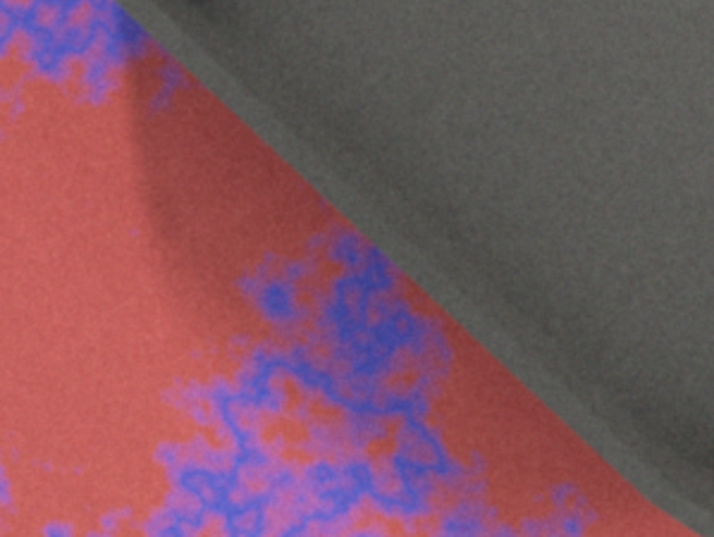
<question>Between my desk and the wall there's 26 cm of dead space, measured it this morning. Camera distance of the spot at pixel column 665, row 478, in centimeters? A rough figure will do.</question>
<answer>23</answer>
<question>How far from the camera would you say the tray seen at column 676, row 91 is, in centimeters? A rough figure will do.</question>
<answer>24</answer>
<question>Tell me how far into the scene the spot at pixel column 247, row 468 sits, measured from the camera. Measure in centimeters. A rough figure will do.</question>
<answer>27</answer>
